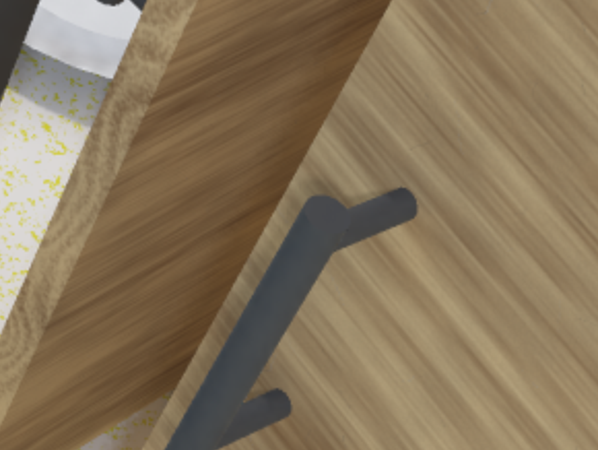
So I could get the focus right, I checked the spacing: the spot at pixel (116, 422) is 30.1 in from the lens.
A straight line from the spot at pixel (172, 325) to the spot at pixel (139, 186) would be 5 in long.
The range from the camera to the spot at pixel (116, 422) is 30.1 in.
